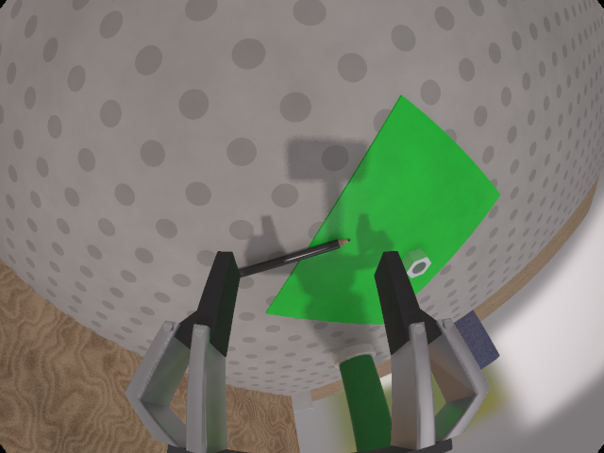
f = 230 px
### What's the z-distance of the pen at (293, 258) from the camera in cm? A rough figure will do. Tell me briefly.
Seen from the camera, the pen at (293, 258) lies at a depth of 22 cm.

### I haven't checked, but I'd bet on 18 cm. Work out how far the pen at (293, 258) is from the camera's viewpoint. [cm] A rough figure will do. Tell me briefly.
The range from the camera to the pen at (293, 258) is 22 cm.

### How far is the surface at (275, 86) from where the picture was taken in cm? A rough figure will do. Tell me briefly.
In camera coordinates, the surface at (275, 86) has a depth of 14 cm.

